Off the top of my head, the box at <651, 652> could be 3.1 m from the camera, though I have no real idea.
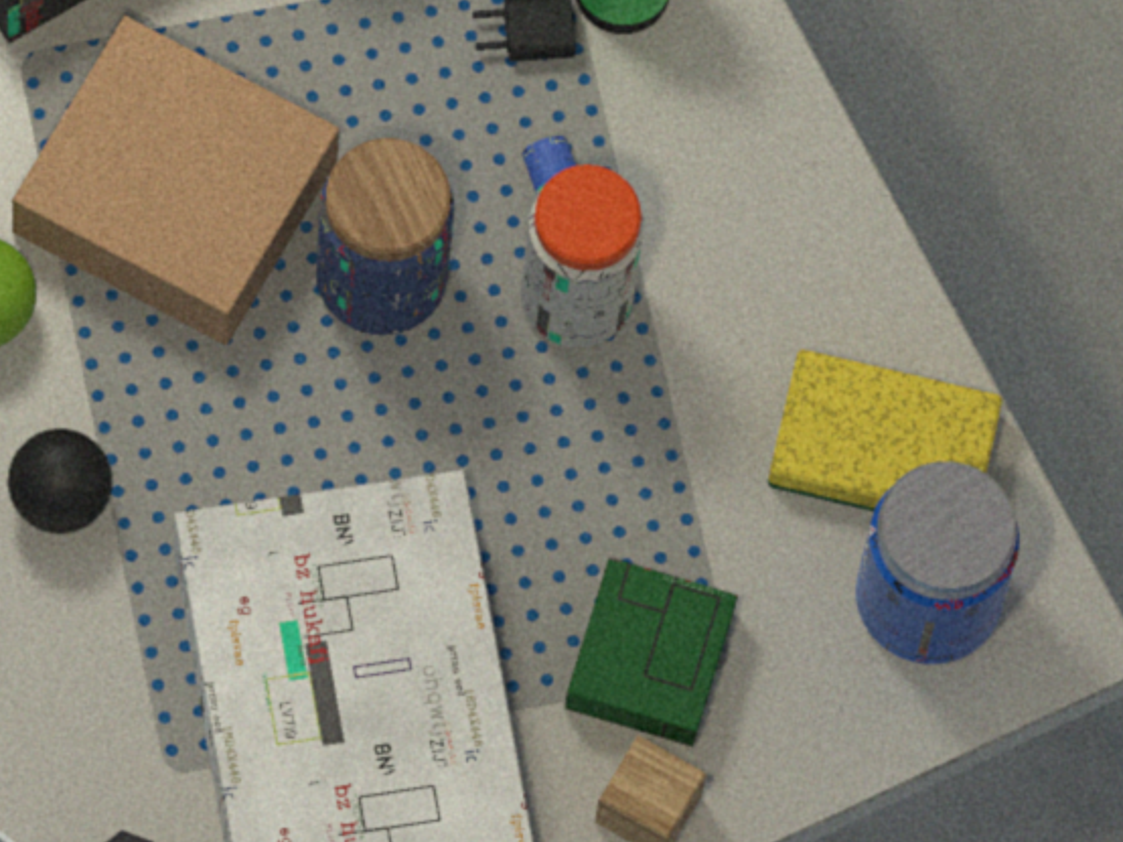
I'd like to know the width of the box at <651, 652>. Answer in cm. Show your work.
Distance ≈ 461.9 cm
Endpoints: (587, 632), (715, 671)
Span in pixels = √((715 - 587)² + (671 - 632)²) = 134 px
Focal length ≈ 8660 px
True span = distance × span in pixels / focal length = 461.9 × 134 / 8660 = 7.1 cm
